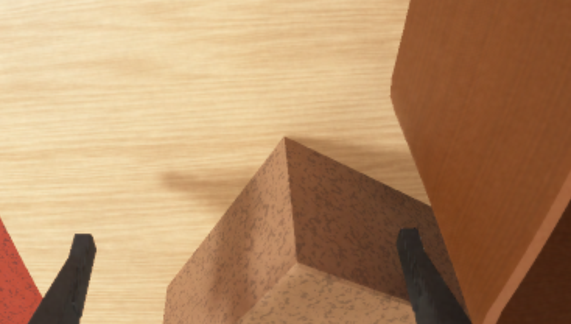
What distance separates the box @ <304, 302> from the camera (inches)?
It's roughly 5.5in from the lens.

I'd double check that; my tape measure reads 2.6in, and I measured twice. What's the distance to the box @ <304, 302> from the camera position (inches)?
According to the information above, 2.6in.

